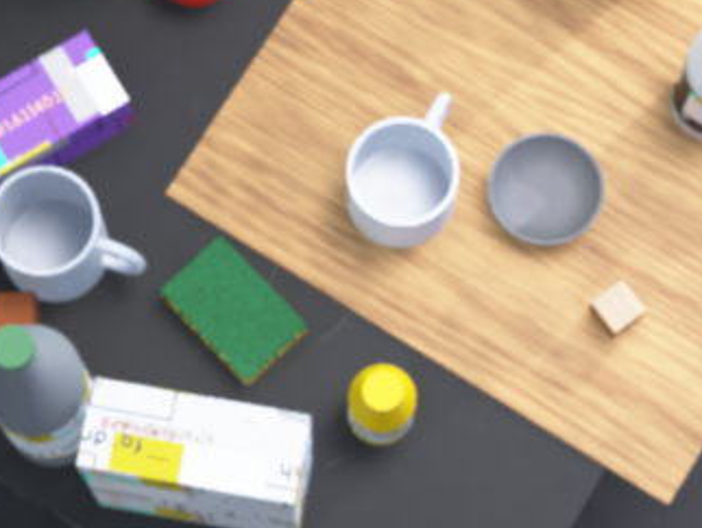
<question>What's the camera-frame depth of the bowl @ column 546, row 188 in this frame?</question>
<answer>2.18 metres</answer>
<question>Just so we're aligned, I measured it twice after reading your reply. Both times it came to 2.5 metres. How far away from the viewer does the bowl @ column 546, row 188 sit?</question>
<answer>2.5 metres</answer>
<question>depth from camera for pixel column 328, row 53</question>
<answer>2.53 metres</answer>
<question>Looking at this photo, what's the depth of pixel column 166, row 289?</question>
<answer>2.46 metres</answer>
